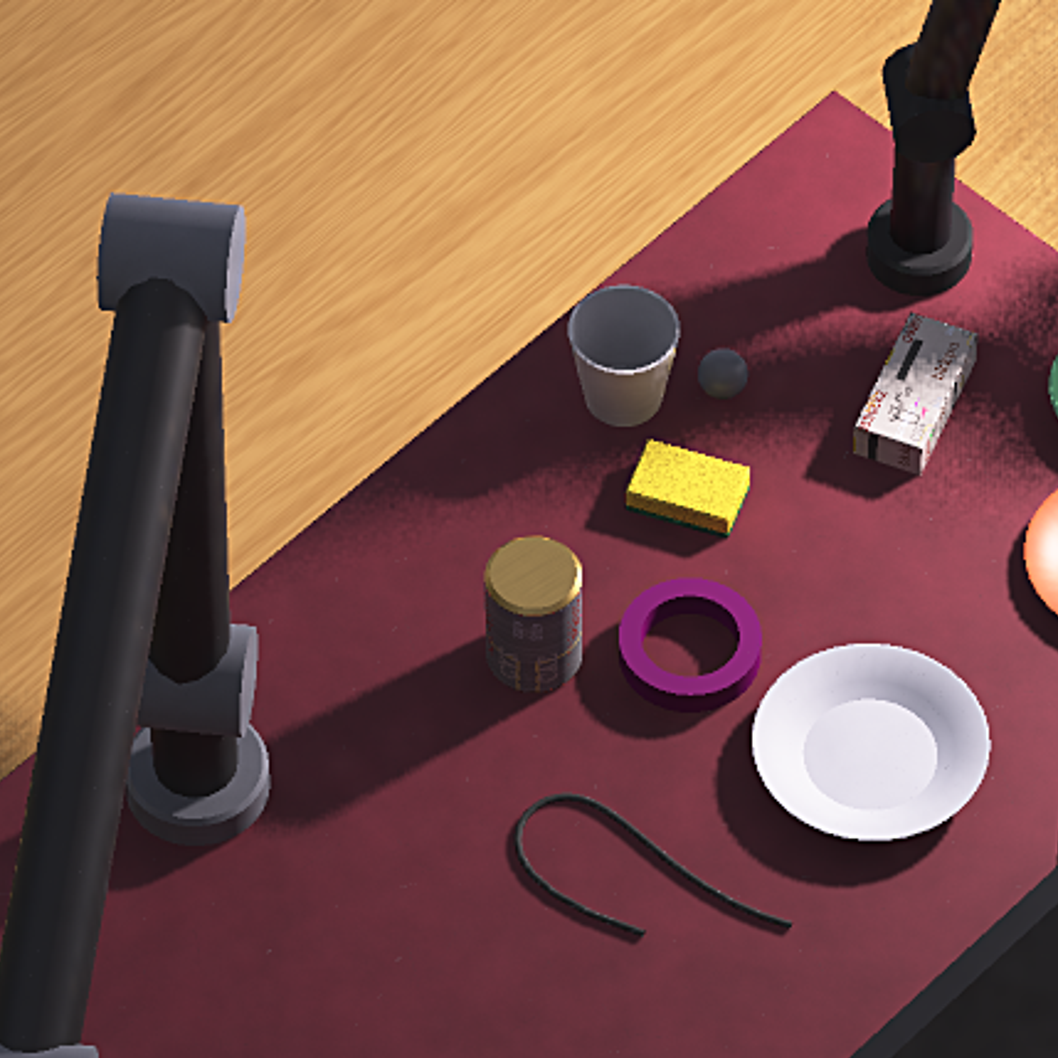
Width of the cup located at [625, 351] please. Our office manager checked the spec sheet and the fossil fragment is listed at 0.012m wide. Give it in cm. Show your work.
Depth ≈ 534.0 cm
Edge pixels: (575, 356), (672, 356)
Size in pixels = 672 − 575 = 97 px
Focal length ≈ 6790 px
Physical size = depth × size in pixels ÷ focal length = 534.0 × 97 ÷ 6790 = 7.6 cm
